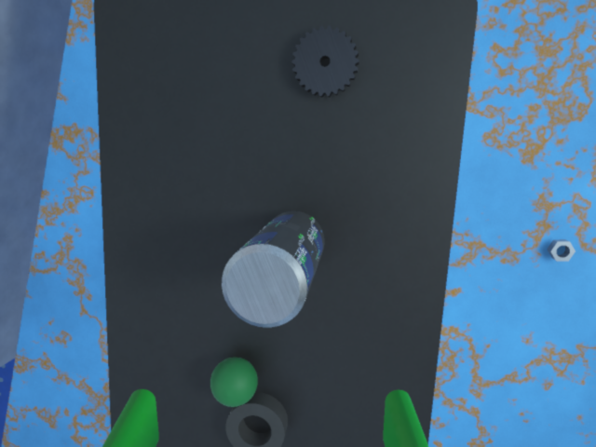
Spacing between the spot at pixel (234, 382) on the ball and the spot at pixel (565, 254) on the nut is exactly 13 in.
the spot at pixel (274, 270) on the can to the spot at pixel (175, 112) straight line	8.8 in
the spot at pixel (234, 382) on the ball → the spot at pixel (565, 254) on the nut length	13 in
